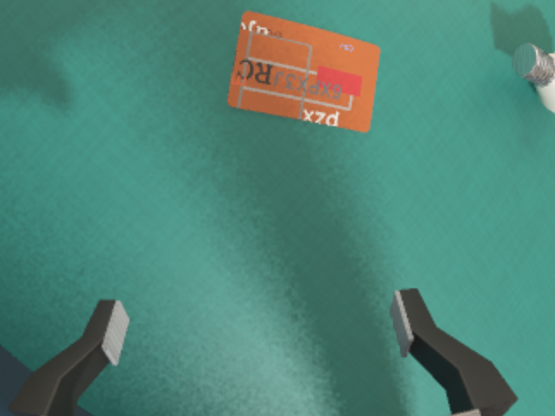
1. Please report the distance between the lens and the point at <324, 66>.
Close to 21.5 cm.
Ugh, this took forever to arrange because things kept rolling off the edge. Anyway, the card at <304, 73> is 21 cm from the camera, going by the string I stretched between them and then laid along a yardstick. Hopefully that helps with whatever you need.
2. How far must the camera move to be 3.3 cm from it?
Going by the figure you gave, it's 17.7 cm.
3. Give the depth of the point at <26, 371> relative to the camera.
Depth: 32.8 cm.
